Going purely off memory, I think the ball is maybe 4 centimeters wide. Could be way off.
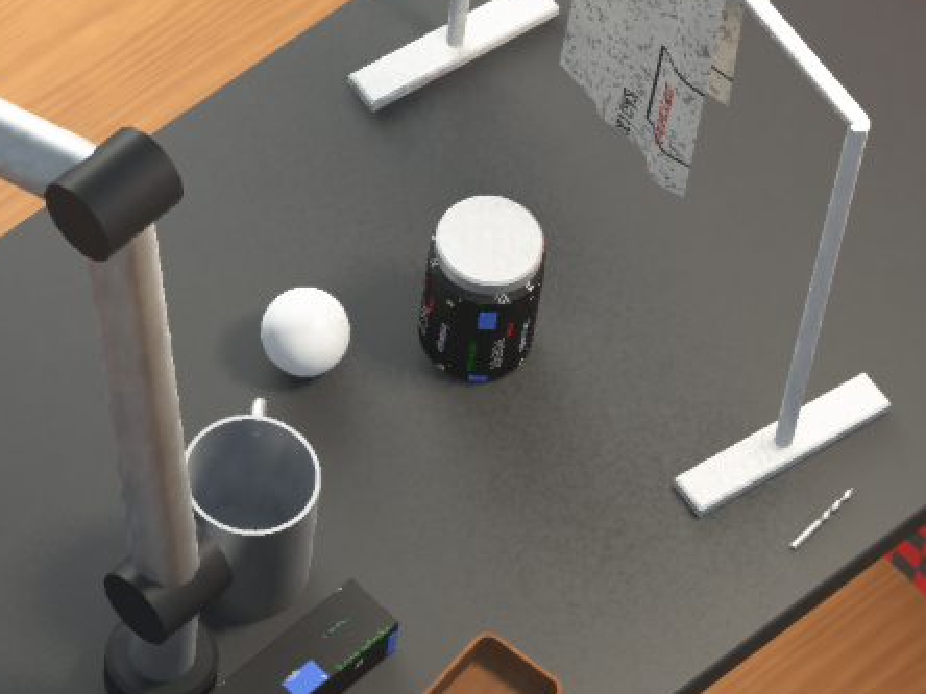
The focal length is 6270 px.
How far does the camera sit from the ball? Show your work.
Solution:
True size ≈ 5.9 cm
Edges: (261, 332), (349, 332)
Size in the image = 349 - 261 = 88 px
Distance from the camera = focal length · true size / size in the image = 6270 · 5.9 / 88 = 420.4 cm
